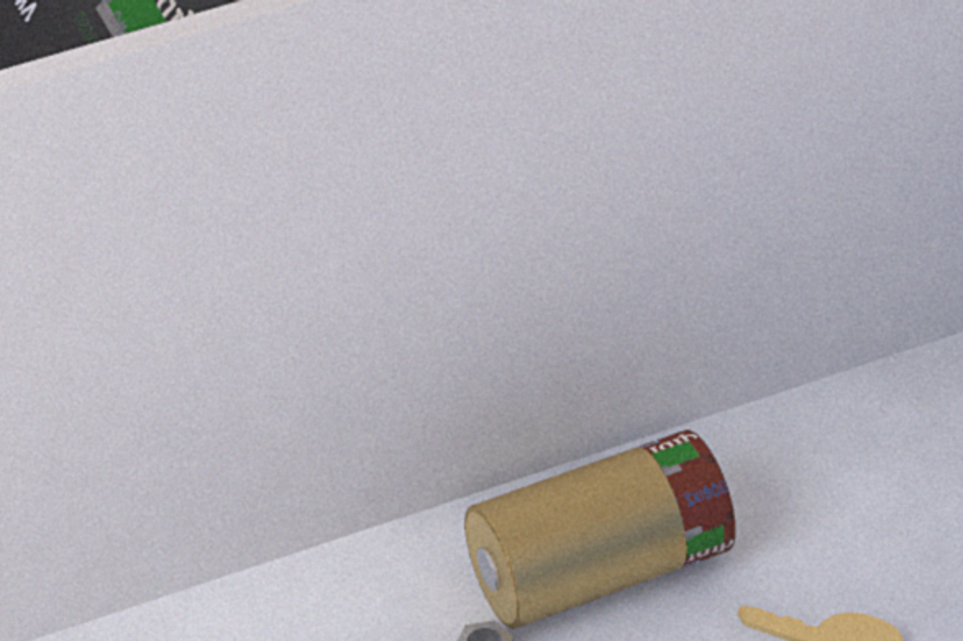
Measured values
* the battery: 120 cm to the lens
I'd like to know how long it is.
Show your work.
Depth = 120.0 cm (your figure)
Opposite edges: (475, 573), (726, 482)
Size in the image = √((726 − 475)² + (573 − 482)²) = 267 px
Focal length ≈ 4080 px
Actual size = depth × size in the image ÷ focal length = 120.0 × 267 ÷ 4080 = 7.9 cm
